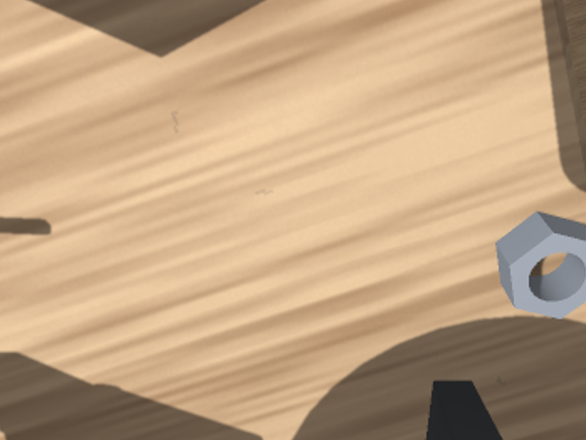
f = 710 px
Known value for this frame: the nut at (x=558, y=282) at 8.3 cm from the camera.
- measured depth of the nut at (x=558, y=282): 8.3 cm.
